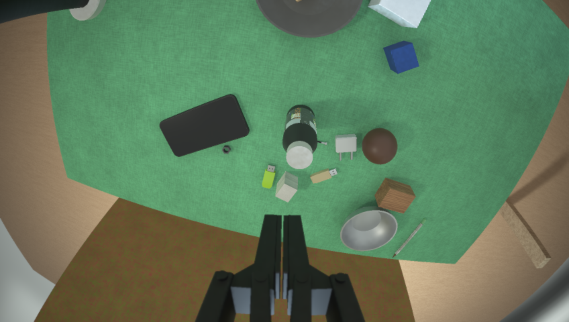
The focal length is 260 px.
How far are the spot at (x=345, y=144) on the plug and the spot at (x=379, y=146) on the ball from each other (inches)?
~2.4 inches
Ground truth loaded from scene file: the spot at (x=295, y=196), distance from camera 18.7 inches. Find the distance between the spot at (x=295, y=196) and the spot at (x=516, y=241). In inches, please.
~104.5 inches
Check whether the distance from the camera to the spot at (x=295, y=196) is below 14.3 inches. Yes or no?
No
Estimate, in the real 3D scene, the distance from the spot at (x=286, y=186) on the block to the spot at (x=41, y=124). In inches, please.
~85.7 inches
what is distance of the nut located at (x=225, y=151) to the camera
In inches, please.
~17 inches
